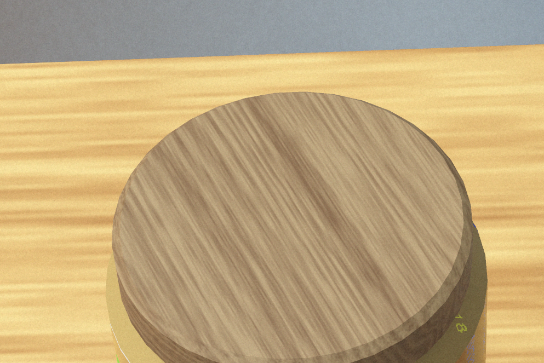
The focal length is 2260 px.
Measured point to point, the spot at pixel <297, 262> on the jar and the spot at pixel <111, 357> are 7 inches apart.
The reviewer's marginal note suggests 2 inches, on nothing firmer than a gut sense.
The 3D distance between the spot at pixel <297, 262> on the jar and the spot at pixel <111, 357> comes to 7 inches.
